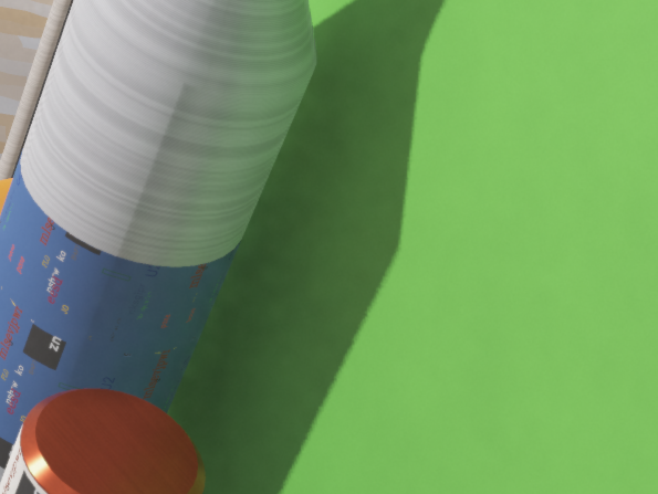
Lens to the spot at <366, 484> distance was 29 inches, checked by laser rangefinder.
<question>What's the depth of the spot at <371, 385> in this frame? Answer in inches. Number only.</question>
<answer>28.9</answer>
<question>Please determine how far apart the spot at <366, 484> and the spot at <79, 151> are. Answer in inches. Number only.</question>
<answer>6.3</answer>
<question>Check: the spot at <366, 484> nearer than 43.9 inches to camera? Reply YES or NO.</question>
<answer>YES</answer>
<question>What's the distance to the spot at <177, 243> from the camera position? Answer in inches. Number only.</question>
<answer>28.5</answer>
